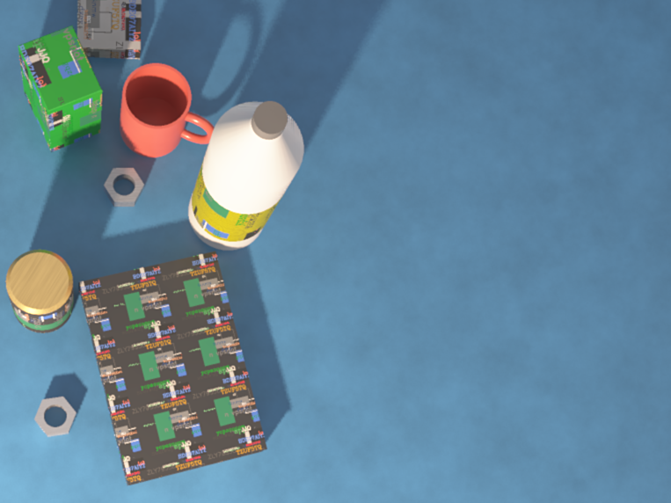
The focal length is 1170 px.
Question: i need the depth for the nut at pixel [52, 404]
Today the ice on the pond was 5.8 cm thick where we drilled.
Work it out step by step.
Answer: Actual span ≈ 3.9 cm
Edges: (40, 427), (69, 405)
Span in the image = sqrt((69 - 40)^2 + (427 - 405)^2) = 36 px
Depth = focal length * actual span / span in the image = 1170 * 3.9 / 36 = 126.8 cm
